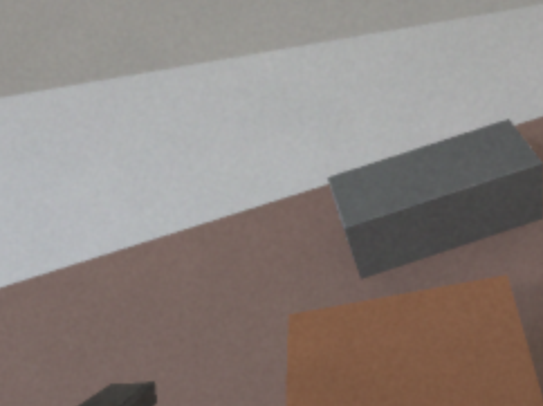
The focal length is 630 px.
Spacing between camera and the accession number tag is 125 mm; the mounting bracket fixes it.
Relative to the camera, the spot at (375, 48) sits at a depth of 337 mm.
